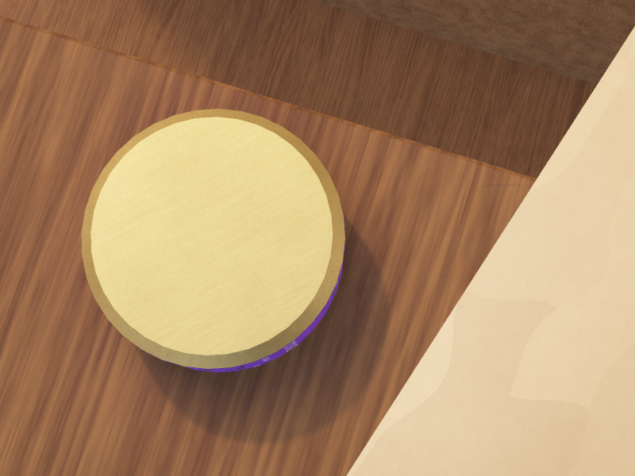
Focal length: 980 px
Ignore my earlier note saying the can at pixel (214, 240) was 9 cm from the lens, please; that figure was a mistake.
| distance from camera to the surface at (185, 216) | 31 cm. |
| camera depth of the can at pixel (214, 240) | 31 cm. |
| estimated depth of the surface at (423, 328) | 34 cm. |
